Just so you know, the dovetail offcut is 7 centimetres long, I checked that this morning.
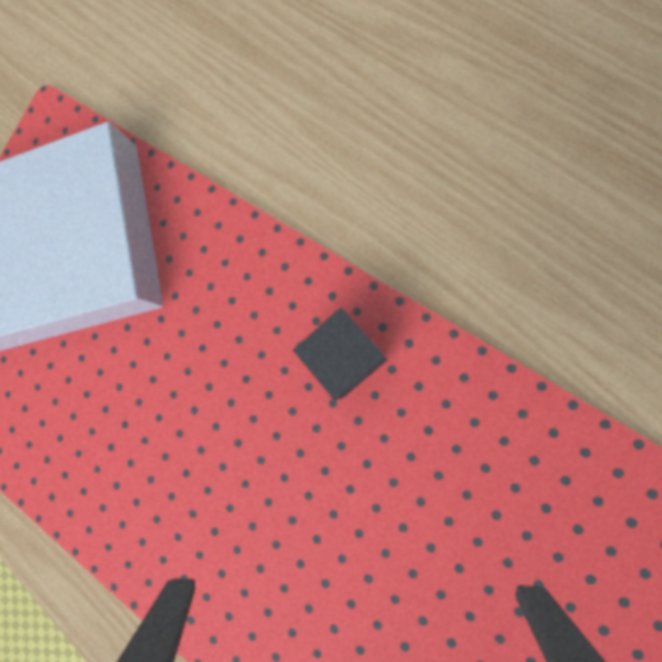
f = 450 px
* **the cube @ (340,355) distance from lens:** 21.5 centimetres
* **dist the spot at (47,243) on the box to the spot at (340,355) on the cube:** 18.4 centimetres
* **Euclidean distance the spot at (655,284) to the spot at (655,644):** 16.8 centimetres
